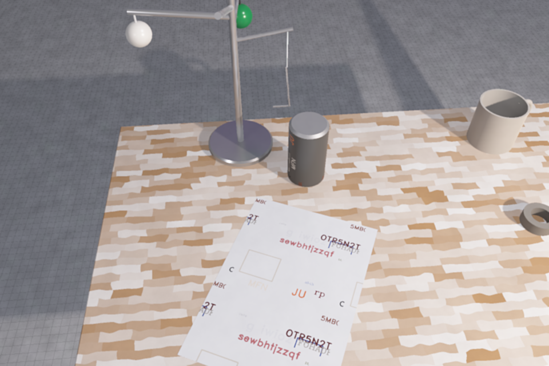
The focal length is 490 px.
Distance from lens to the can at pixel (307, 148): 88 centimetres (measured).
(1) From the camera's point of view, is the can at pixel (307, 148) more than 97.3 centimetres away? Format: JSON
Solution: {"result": false}
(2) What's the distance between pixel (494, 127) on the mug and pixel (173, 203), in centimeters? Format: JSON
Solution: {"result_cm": 64.7}
